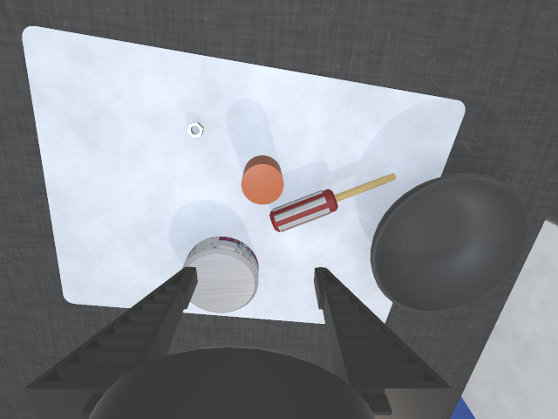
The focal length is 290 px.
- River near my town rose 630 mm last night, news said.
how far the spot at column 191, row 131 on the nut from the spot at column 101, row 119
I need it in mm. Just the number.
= 85
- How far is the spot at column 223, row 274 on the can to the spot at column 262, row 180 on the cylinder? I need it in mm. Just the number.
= 113
